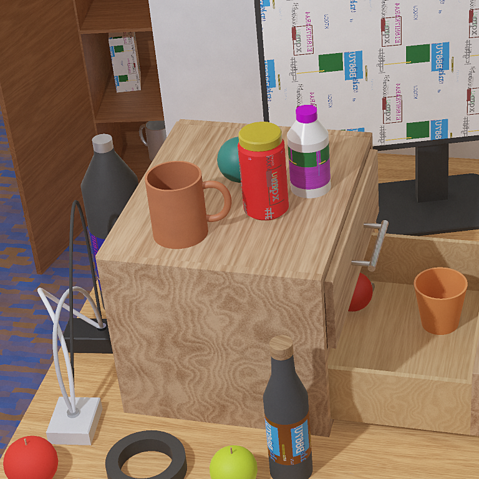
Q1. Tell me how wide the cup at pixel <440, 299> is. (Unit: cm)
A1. 7cm

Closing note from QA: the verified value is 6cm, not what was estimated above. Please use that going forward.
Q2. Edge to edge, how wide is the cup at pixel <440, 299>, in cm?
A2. 6cm

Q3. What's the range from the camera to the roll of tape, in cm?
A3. 145cm

